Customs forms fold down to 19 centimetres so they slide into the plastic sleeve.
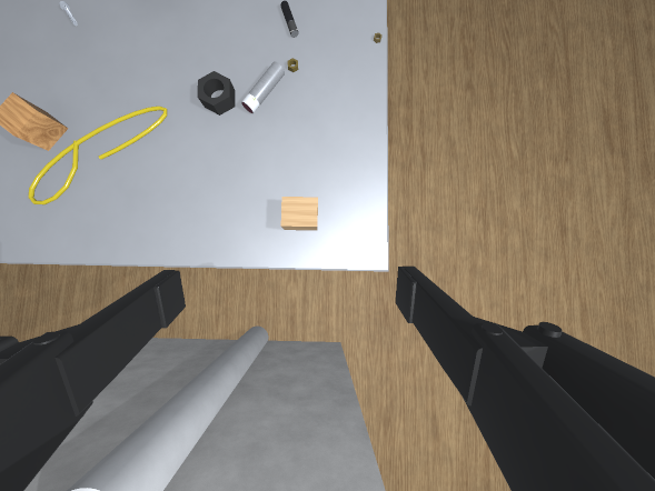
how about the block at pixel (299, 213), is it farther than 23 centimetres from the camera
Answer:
Yep.
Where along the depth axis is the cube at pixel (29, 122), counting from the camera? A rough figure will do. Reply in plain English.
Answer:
It's about 28 centimetres away.
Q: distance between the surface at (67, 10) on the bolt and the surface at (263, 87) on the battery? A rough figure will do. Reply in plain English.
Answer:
Around 28 centimetres.
